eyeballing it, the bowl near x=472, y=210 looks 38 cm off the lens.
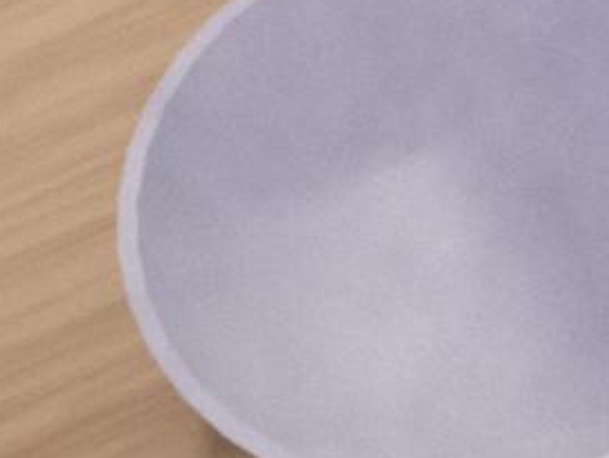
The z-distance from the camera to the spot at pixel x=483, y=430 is 37.9 cm.
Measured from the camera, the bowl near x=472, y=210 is 40 cm away.
